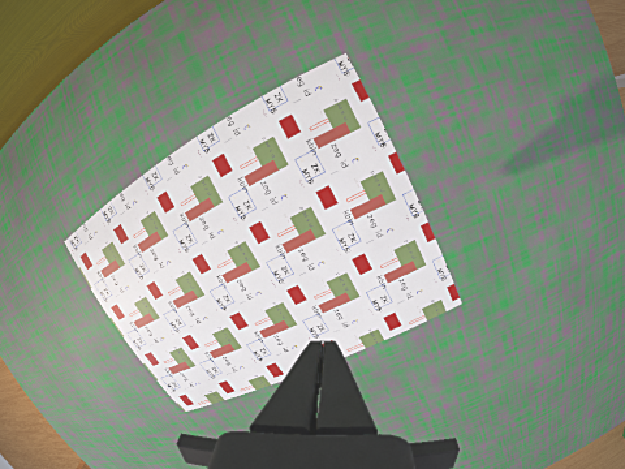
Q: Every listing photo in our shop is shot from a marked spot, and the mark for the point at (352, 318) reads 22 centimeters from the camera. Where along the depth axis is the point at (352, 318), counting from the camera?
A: From what you told me, 22 centimeters.
